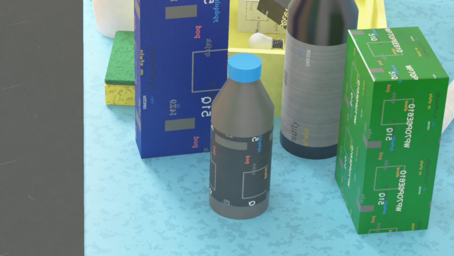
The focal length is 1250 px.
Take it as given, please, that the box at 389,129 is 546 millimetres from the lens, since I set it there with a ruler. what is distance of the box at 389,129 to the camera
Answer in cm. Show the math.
Depth ≈ 54.6 cm, as given
There's nothing to calculate: the depth is 54.6 cm.
